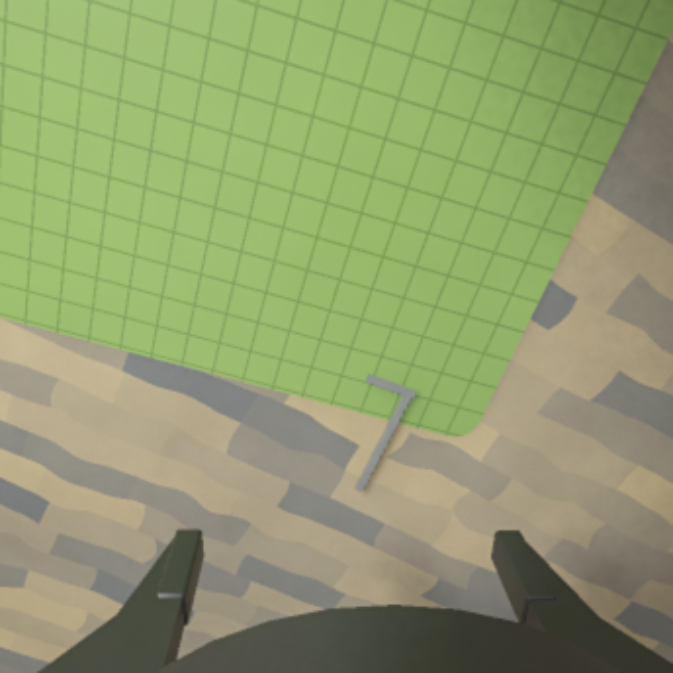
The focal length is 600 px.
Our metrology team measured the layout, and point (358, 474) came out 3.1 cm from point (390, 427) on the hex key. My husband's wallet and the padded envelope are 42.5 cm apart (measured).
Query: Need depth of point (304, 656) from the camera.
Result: 5.9 cm
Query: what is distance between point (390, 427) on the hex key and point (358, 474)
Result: 3.1 cm
